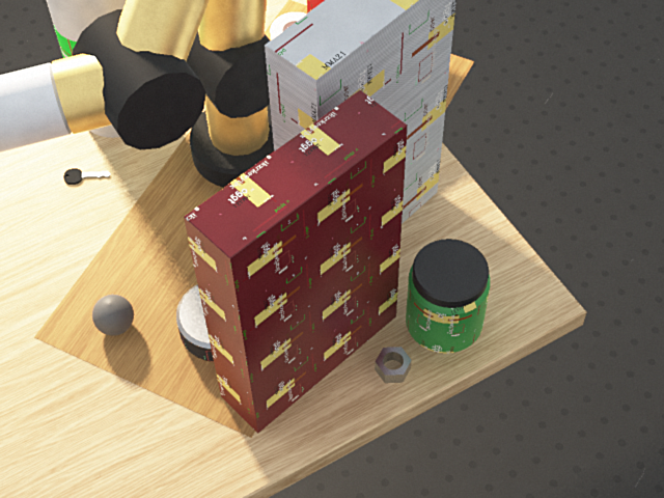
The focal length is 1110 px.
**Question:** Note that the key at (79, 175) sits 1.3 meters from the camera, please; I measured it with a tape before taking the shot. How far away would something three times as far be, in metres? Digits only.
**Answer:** 3.9

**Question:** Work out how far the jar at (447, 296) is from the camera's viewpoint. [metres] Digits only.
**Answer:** 1.079

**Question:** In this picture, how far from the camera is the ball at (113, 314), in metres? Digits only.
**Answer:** 1.145

